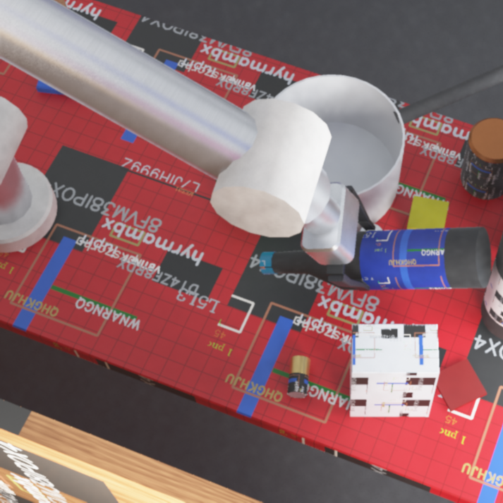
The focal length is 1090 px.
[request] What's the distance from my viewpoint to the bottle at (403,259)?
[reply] 1.34 m.
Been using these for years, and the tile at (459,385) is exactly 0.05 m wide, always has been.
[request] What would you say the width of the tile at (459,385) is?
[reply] 0.05 m.
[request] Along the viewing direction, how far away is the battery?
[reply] 1.31 m.
